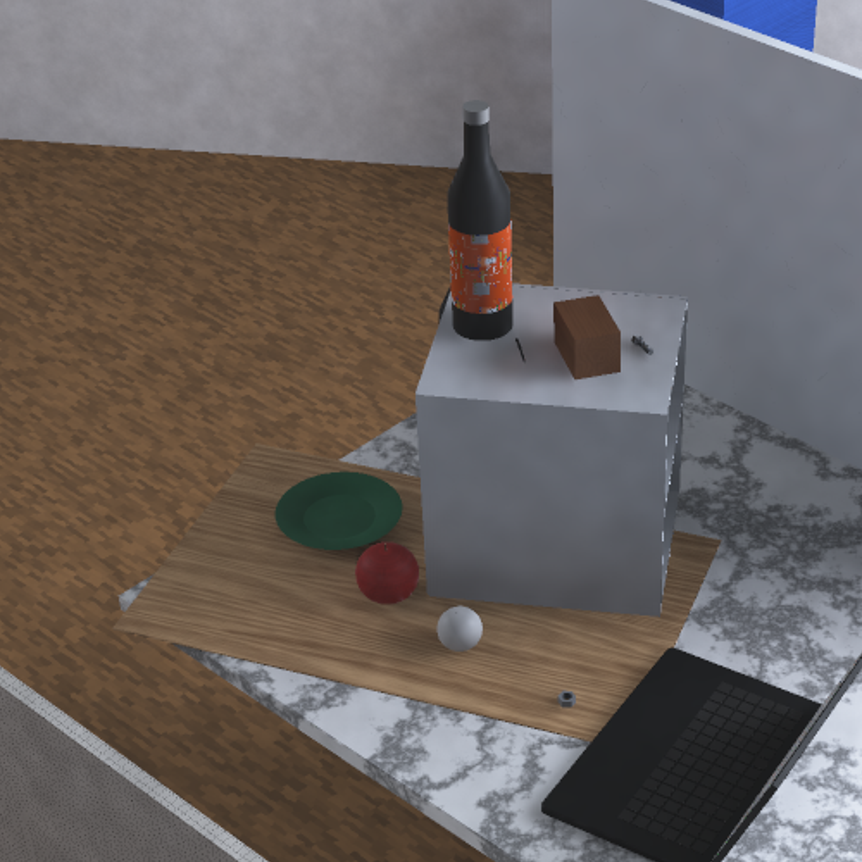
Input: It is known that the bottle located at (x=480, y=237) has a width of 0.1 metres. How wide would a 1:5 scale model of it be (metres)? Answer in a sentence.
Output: That comes to 0.02 metres.
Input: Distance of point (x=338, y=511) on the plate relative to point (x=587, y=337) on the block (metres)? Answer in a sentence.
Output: I get 0.72 metres.
